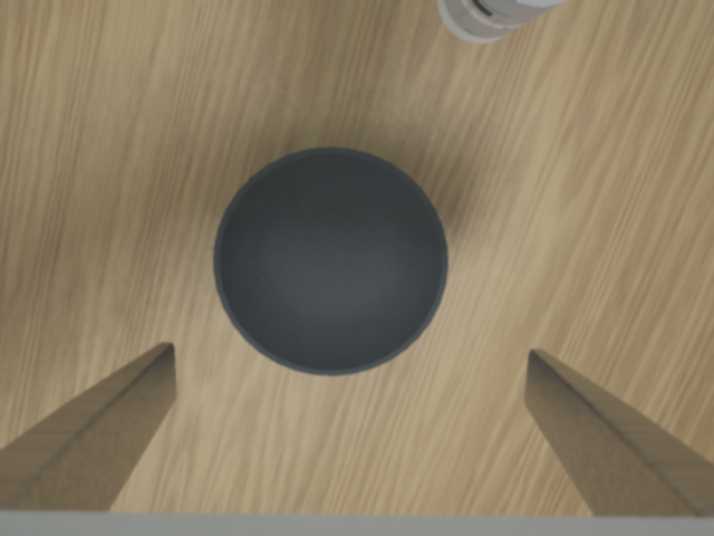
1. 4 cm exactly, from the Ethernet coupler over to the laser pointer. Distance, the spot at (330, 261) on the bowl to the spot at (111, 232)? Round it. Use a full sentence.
Between the spot at (330, 261) on the bowl and the spot at (111, 232), the distance is 11 cm.
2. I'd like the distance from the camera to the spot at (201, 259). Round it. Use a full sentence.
The spot at (201, 259) has a depth from the camera of 29 cm.
